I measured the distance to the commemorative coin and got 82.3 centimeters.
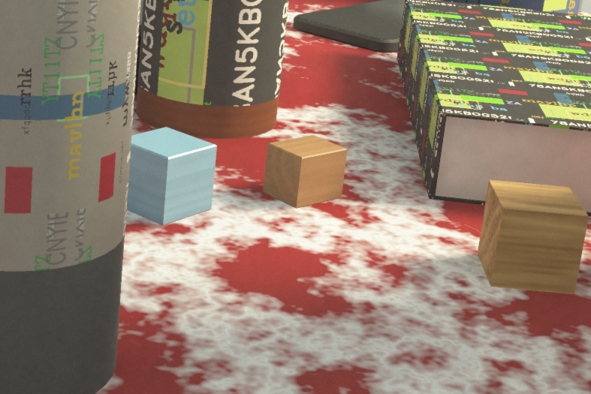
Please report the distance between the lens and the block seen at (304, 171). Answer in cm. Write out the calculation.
Actual size ≈ 3.1 cm
Opposite edges: (265, 167), (343, 175)
Size in the image = √((343 - 265)² + (175 - 167)²) = 78 px
Focal length ≈ 1240 px
Distance = focal length · actual size / size in the image = 1240 · 3.1 / 78 = 49.3 cm
